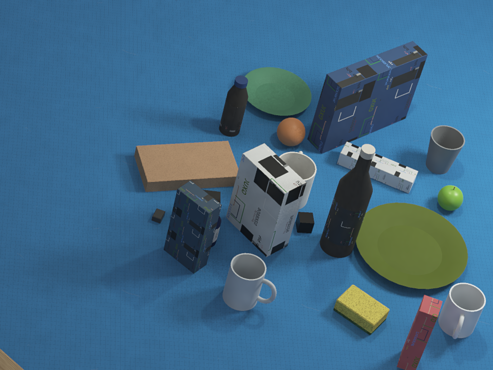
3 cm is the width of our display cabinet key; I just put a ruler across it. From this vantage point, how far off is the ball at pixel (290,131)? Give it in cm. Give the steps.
Actual size ≈ 6.6 cm
Edge pixels: (281, 121), (301, 141)
Size in the image = √((301 − 281)² + (141 − 121)²) = 28 px
Focal length ≈ 1620 px
Distance = focal length × actual size / size in the image = 1620 × 6.6 / 28 = 381.9 cm
